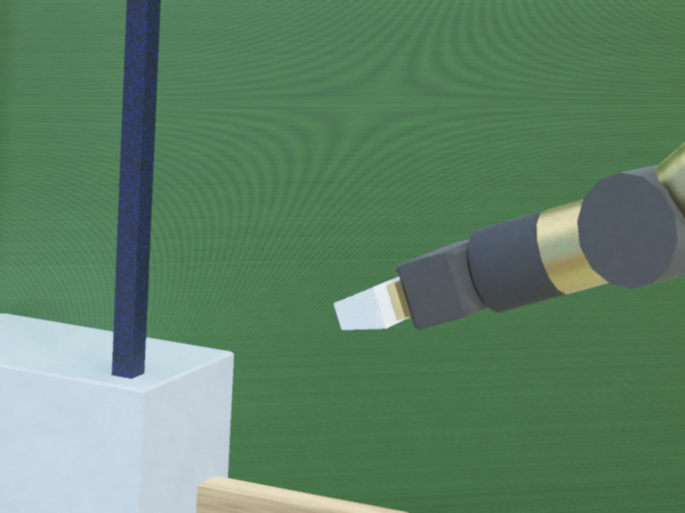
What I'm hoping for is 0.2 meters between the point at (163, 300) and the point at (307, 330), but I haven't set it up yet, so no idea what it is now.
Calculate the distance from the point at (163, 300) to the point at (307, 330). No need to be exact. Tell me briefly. Estimated: 0.3 meters.
